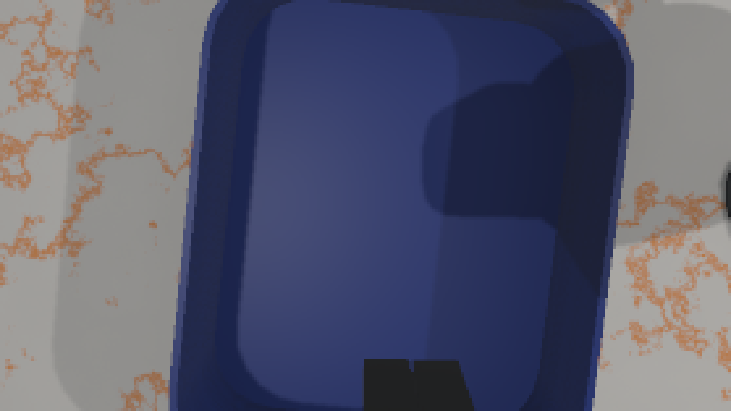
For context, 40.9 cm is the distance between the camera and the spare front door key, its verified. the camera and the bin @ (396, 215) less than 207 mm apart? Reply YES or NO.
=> NO.
